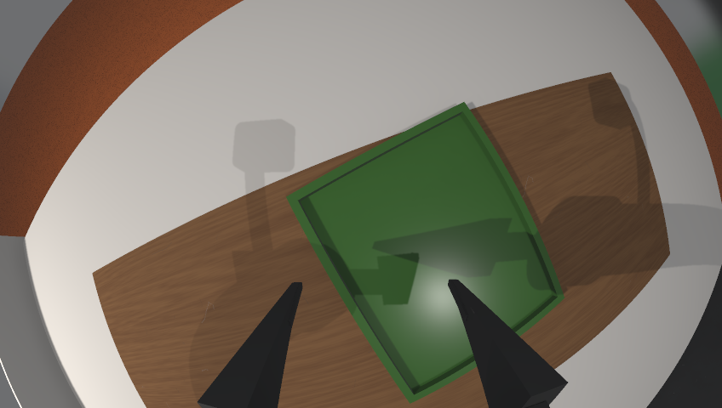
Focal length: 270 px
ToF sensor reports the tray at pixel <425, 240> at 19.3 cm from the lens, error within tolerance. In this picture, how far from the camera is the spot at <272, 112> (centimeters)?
The depth is 21 cm.
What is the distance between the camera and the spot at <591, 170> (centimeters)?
19.9 cm from the camera.
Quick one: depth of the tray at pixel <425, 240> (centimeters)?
19.3 cm, going by the figure you gave.
